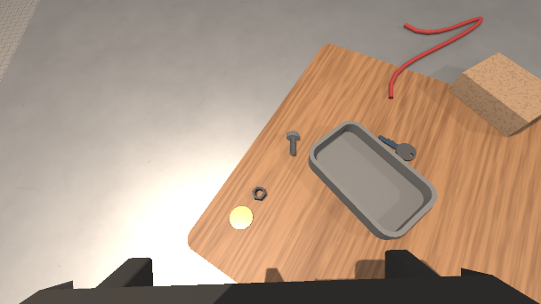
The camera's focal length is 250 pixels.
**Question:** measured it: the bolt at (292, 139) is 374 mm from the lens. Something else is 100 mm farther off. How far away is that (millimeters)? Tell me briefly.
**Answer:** That comes to 474 mm.

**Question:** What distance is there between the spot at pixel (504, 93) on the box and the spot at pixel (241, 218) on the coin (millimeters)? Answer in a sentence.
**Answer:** The straight-line distance between the spot at pixel (504, 93) on the box and the spot at pixel (241, 218) on the coin is 413 mm.

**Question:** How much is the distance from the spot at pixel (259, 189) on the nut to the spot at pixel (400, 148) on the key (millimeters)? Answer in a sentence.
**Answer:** The segment joining the spot at pixel (259, 189) on the nut and the spot at pixel (400, 148) on the key has a length of 217 mm.

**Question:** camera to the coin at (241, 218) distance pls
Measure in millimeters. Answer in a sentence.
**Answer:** The distance between the lens and the coin at (241, 218) is 336 mm.

